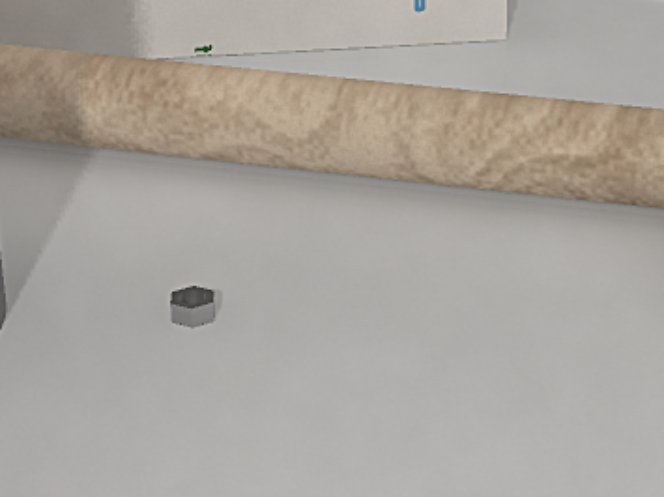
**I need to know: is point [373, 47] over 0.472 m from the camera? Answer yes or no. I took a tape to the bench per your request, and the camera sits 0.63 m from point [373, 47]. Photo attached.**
yes

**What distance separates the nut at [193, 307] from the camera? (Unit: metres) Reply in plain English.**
0.478 m from the camera.

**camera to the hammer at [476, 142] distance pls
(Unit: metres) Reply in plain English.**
0.525 m.

